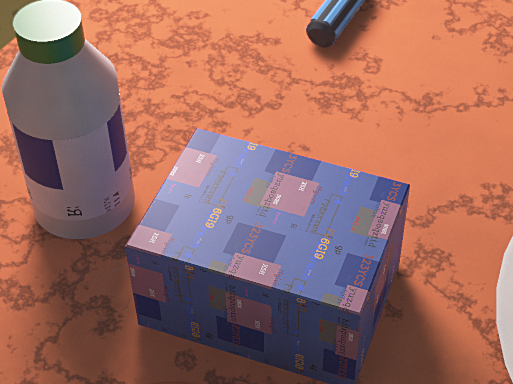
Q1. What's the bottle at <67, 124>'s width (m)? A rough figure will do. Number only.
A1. 0.05

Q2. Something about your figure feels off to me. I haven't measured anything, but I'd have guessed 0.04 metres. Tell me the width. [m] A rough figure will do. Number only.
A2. 0.05

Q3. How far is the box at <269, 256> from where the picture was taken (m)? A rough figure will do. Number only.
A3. 0.46

